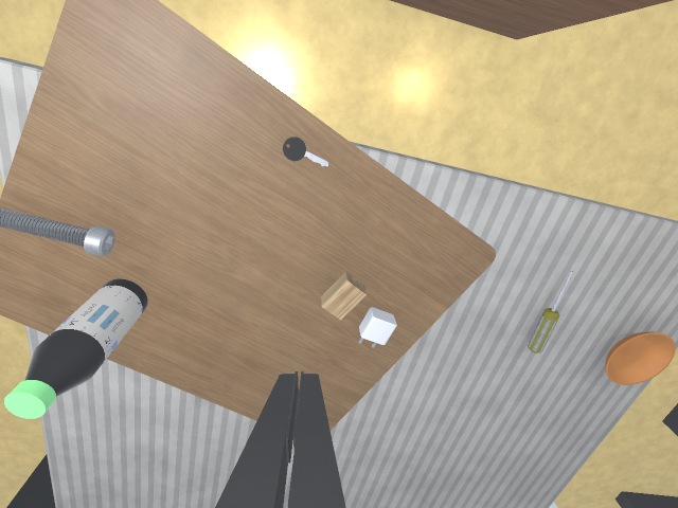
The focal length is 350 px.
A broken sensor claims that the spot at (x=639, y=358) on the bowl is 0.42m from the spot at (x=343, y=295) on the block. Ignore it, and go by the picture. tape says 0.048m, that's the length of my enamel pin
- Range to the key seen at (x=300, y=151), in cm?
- 36 cm
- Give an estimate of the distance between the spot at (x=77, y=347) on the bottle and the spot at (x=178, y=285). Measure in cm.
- 12.3 cm
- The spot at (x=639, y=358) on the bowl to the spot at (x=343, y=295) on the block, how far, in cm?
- 45.7 cm
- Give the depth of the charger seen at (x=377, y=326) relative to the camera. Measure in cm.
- 43.3 cm
